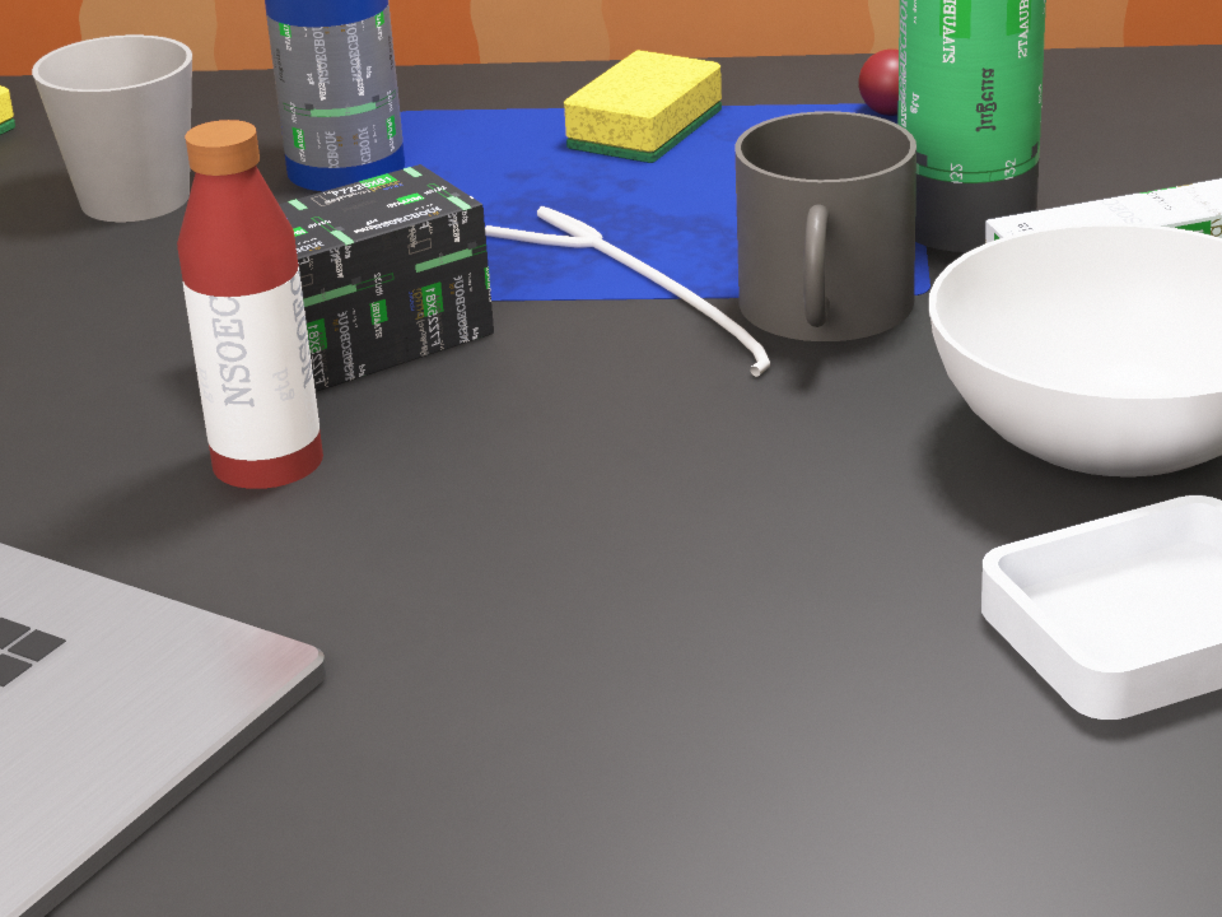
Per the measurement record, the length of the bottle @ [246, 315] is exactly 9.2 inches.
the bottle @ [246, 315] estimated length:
9.2 inches
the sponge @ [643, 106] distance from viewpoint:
75.7 inches
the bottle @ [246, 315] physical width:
2.7 inches
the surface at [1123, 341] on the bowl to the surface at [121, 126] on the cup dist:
30.7 inches
